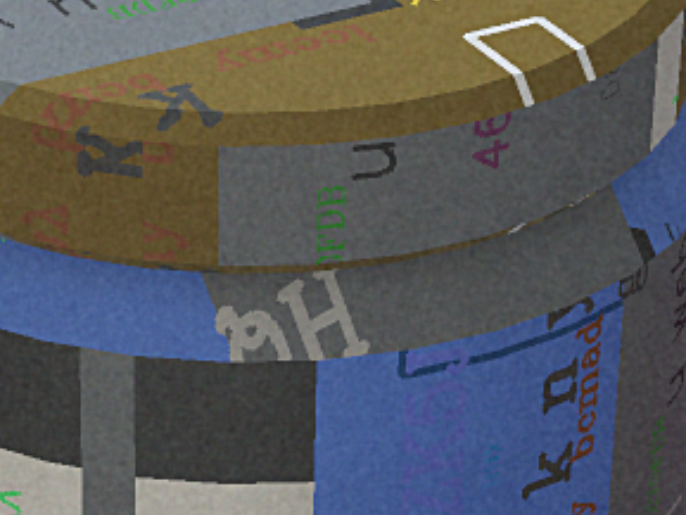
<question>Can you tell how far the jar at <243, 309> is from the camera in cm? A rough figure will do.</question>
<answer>29</answer>
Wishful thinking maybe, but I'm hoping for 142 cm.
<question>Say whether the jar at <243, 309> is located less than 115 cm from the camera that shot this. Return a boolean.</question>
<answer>True</answer>
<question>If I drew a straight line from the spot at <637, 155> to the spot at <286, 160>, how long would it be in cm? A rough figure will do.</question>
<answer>4</answer>
